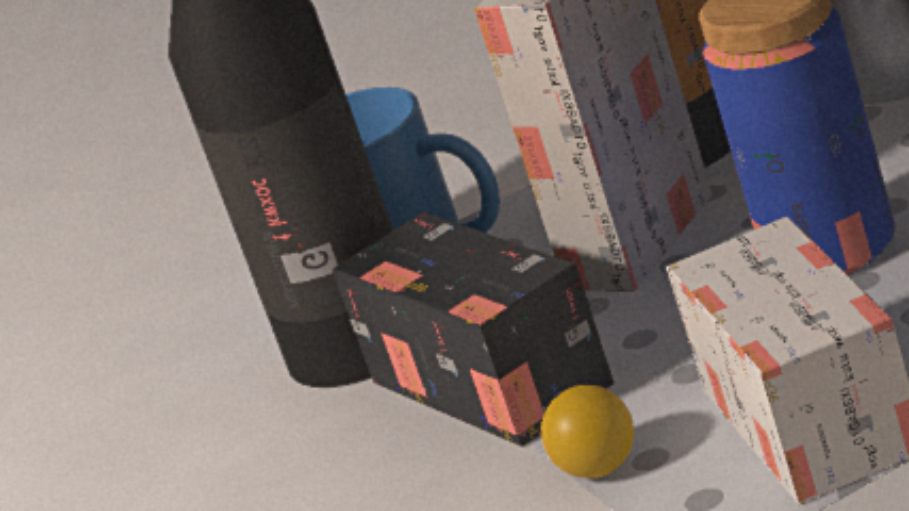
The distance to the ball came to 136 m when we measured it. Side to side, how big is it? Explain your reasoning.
136 m can't be right, so I'll go by the picture.
Distance ≈ 136.3 cm
Edge pixels: (541, 432), (633, 432)
Apparent size = 633 − 541 = 92 px
Focal length ≈ 3000 px
Real size = distance × apparent size ÷ focal length = 136.3 × 92 ÷ 3000 = 4.2 cm
